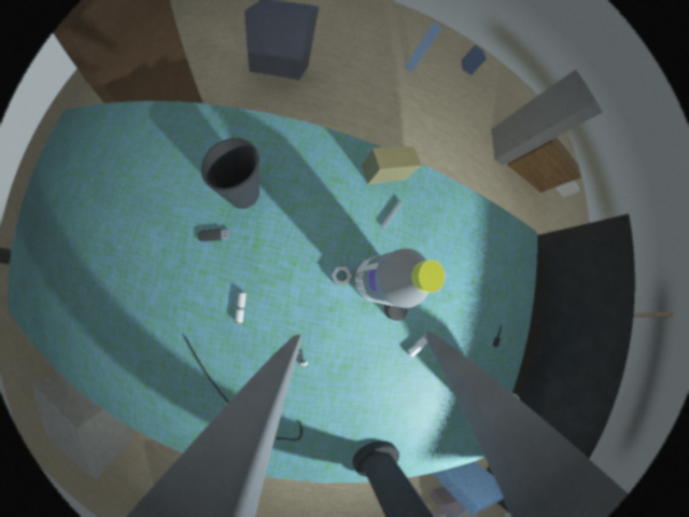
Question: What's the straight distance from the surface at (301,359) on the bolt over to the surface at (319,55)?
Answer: ~226 cm.

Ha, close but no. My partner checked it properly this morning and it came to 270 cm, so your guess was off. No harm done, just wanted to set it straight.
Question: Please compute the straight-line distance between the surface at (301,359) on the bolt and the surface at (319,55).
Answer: 270 cm.

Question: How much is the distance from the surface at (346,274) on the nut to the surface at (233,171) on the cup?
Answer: ~26.9 cm.

